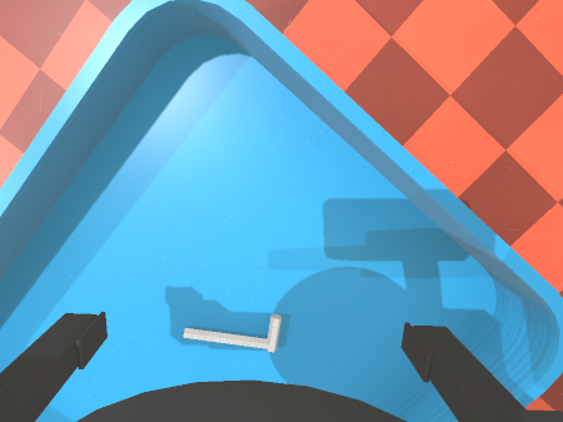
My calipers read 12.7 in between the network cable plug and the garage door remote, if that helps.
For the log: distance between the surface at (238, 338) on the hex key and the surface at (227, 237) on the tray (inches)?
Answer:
2 in
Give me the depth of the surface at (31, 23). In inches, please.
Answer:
5.3 in
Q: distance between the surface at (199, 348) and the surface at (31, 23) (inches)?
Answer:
6.4 in
